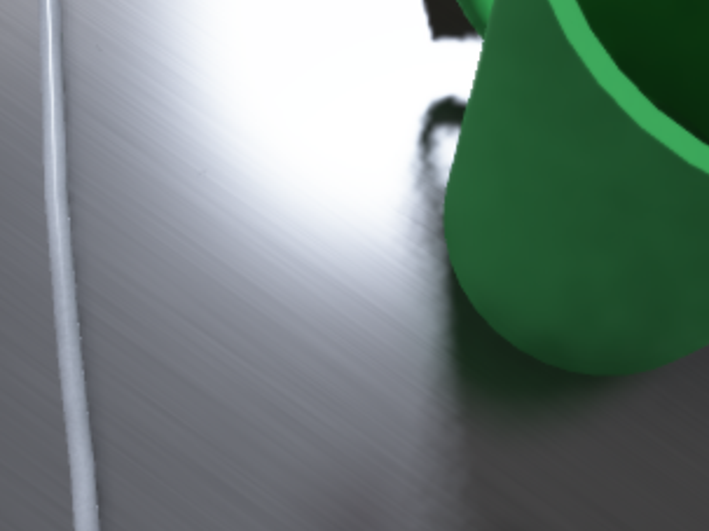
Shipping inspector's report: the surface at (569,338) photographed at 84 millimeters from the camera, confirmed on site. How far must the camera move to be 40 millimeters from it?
44 millimeters.
